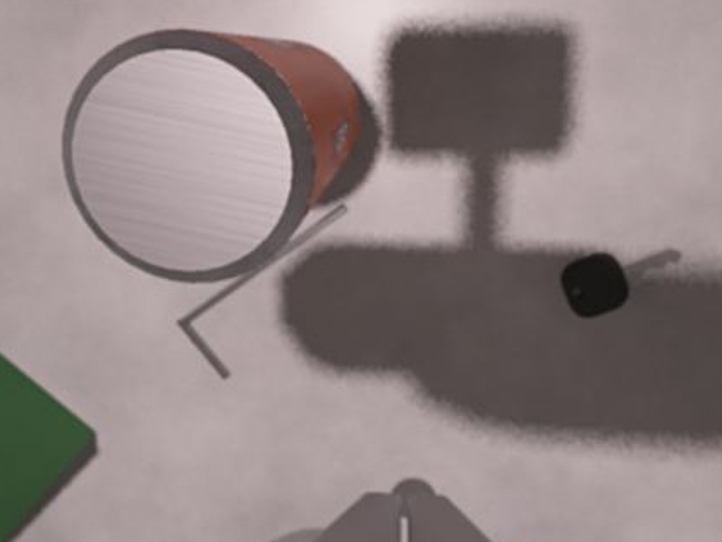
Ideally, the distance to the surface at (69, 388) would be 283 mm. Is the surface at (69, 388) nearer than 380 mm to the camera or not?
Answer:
Yes.
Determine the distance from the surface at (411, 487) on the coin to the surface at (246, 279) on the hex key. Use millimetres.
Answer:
About 114 mm.
